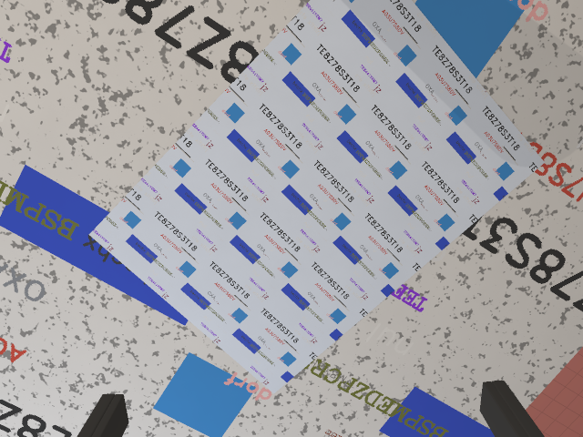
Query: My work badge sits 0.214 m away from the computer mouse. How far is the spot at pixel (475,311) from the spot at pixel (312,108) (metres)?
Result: 0.219 m.
